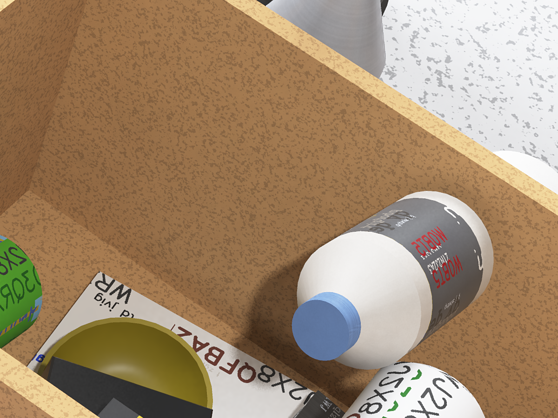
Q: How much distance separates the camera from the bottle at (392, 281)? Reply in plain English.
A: Maybe 0.949m.
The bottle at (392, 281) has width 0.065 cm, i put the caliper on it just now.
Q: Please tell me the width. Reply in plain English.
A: 0.065 cm can't be right. It looks like about 0.065m.
